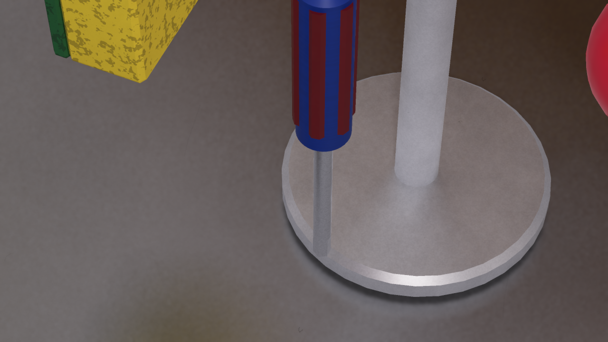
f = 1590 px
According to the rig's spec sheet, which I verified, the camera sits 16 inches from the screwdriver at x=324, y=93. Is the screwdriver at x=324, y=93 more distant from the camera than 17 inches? Nope
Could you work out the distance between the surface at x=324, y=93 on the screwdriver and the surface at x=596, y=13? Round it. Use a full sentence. The vector from the surface at x=324, y=93 on the screwdriver to the surface at x=596, y=13 has a length of 11 inches.
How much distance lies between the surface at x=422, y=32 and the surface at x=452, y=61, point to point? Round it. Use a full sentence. The distance from the surface at x=422, y=32 to the surface at x=452, y=61 is 5 inches.
